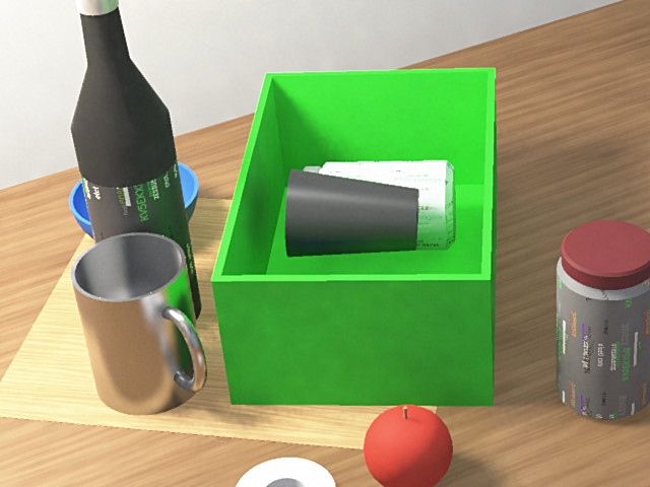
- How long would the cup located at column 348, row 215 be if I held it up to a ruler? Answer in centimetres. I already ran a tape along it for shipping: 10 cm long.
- 10 cm
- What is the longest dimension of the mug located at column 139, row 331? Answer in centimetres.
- roughly 13.5 cm
